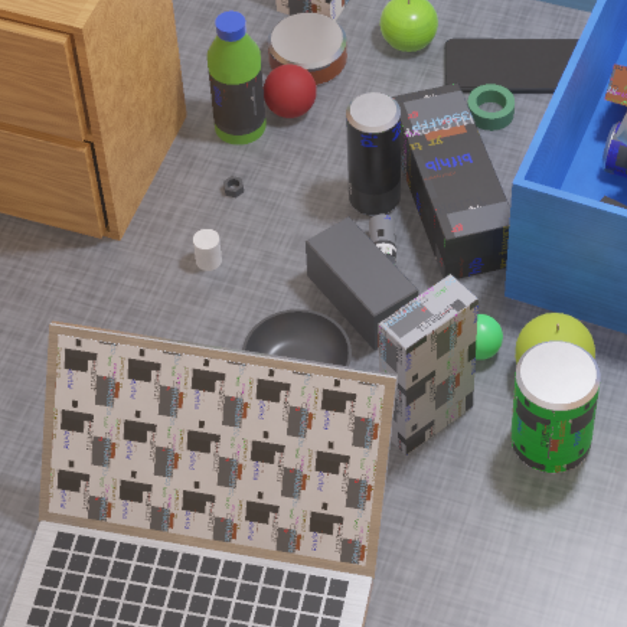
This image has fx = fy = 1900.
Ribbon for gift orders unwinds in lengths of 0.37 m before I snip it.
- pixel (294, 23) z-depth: 2 m
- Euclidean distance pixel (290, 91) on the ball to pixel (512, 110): 0.2 m
